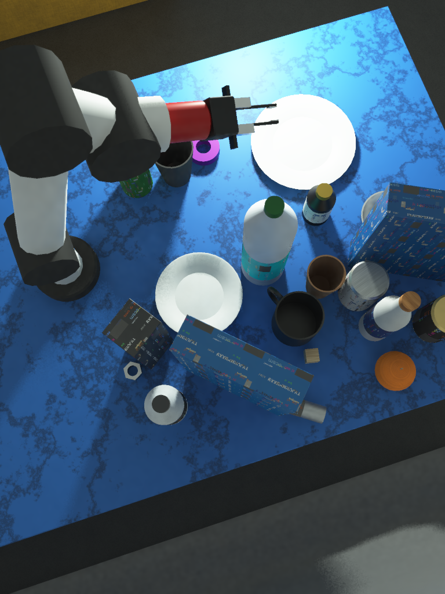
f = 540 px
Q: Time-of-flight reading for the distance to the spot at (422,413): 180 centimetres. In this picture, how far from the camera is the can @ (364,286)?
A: 98.8 centimetres.
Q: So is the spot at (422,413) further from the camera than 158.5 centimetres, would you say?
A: yes
